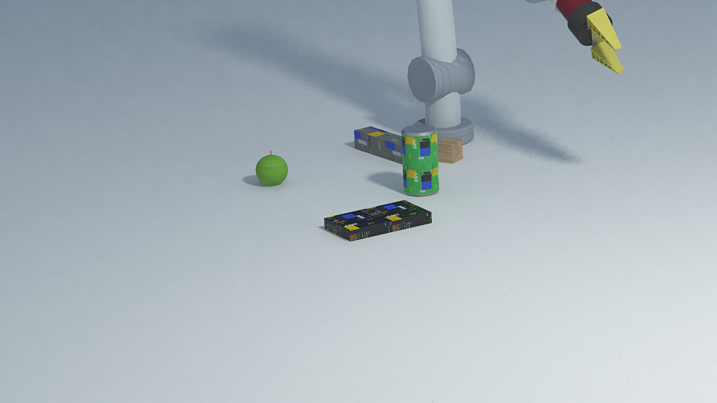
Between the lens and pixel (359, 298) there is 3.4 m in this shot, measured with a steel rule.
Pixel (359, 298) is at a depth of 3.4 m.
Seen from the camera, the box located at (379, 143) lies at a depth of 4 m.
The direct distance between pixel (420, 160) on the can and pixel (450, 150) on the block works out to 0.2 m.
